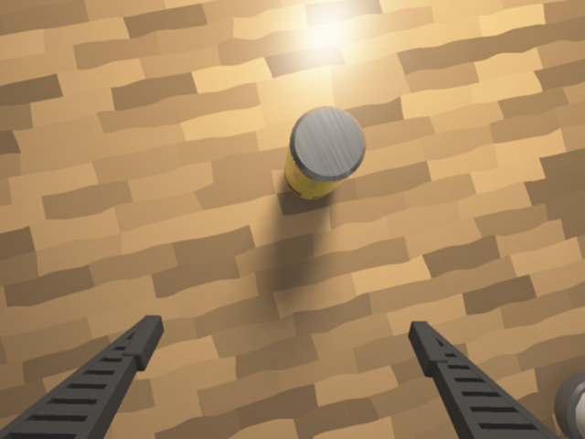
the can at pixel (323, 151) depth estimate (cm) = 26
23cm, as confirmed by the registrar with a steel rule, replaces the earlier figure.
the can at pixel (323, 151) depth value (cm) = 23
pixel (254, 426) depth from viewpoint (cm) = 31.6
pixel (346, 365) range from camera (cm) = 32.7
